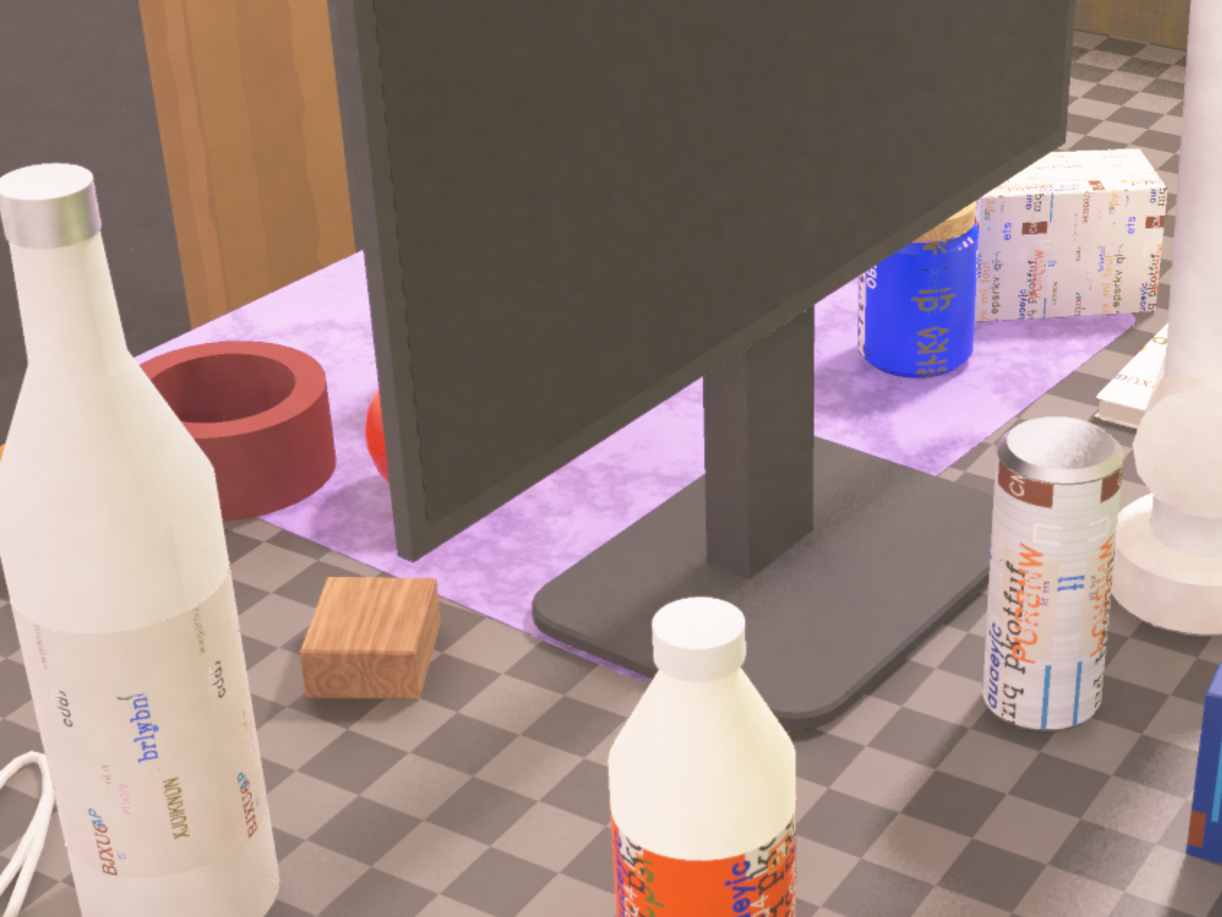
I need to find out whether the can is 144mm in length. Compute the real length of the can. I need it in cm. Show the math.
Depth: about 94.9 cm
Edge pixels: (1038, 731), (1062, 418)
Apparent size = sqrt((1062 - 1038)^2 + (731 - 418)^2) = 314 px
Focal length: about 2210 px
Real size = depth * apparent size / focal length = 94.9 * 314 / 2210 = 13.5 cm
